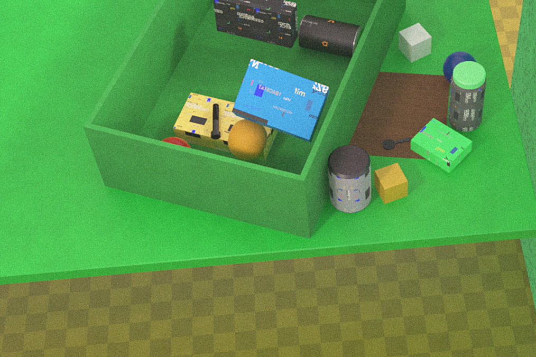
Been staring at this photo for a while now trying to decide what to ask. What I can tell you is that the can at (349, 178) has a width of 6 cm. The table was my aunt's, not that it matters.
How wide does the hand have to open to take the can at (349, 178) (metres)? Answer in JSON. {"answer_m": 0.06}
